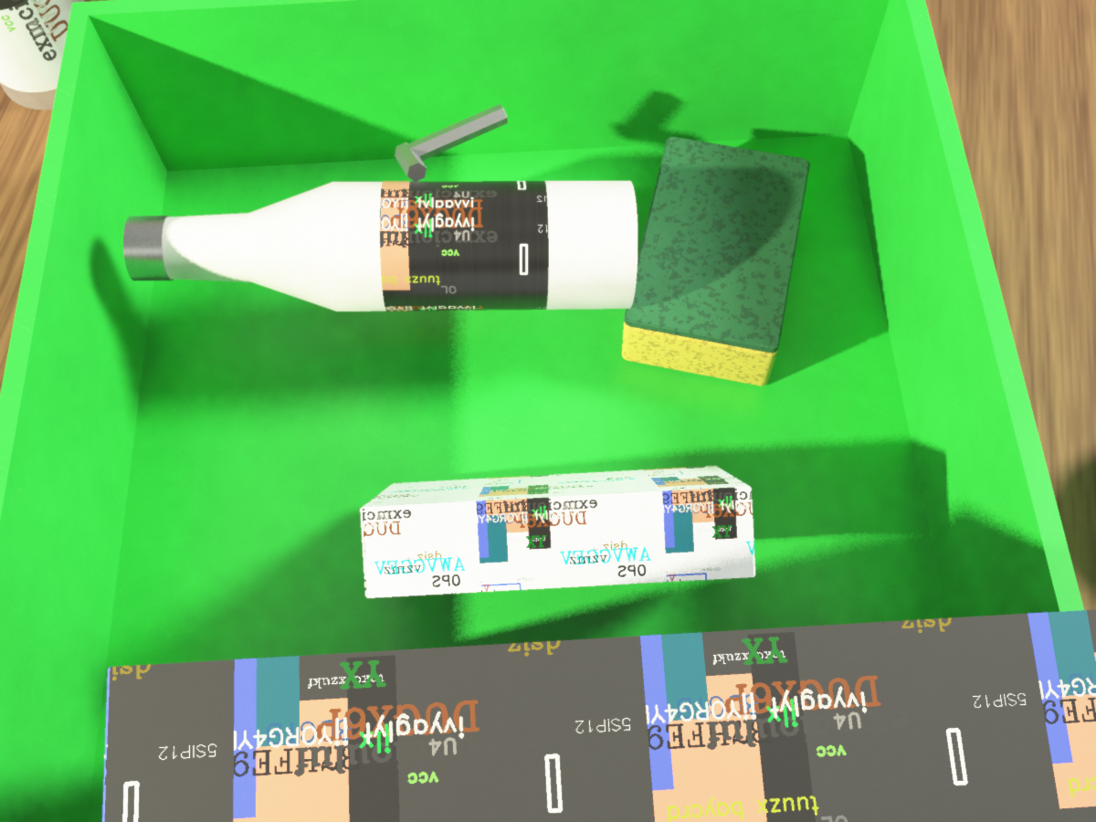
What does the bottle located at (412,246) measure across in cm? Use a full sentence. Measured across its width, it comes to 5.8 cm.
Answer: The bottle located at (412,246) has a width of 5.8 cm.
